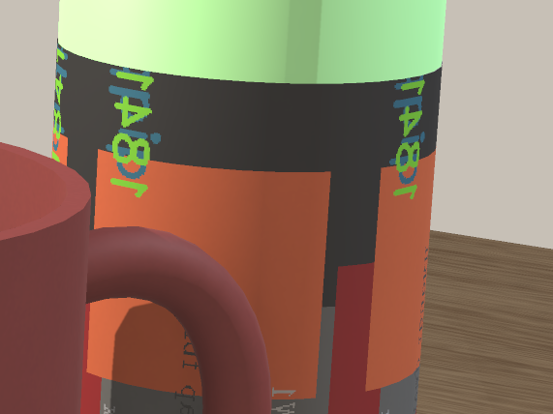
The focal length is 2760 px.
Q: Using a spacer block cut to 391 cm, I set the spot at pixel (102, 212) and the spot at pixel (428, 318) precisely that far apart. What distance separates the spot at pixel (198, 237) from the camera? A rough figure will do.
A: 40 cm
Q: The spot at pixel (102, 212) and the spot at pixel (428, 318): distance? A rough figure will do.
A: 391 cm
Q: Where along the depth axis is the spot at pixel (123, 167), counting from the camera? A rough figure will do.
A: 40 cm
